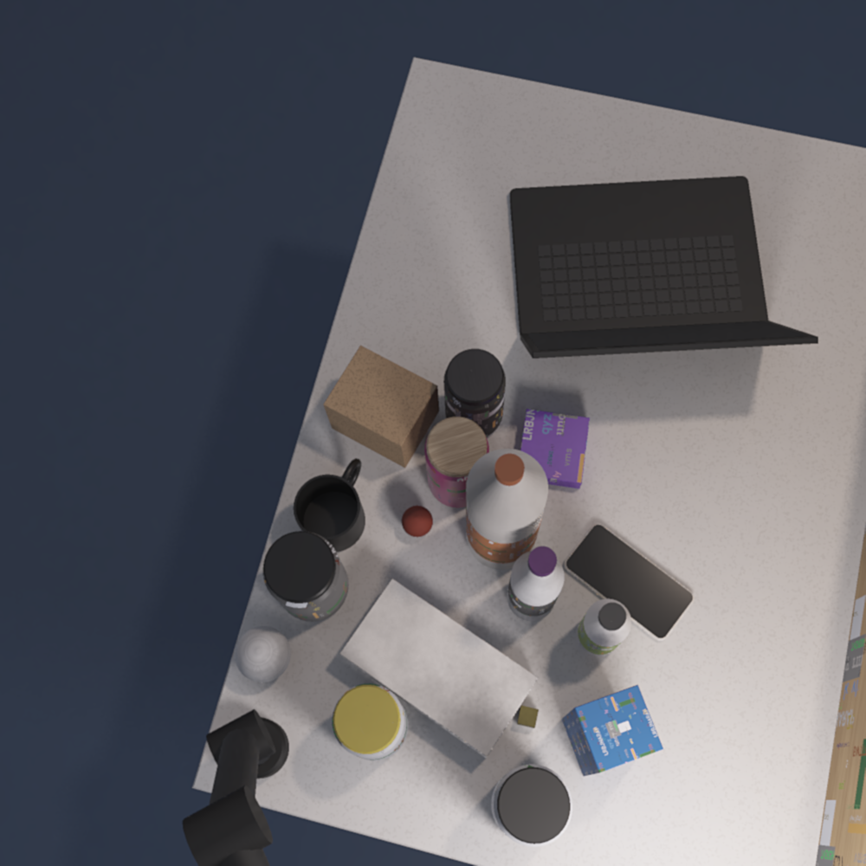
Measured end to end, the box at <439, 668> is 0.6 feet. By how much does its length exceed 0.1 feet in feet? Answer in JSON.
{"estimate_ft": 0.5}

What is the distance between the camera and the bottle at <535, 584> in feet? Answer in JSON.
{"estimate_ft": 3.6}

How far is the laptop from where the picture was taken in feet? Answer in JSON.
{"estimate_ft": 4.5}

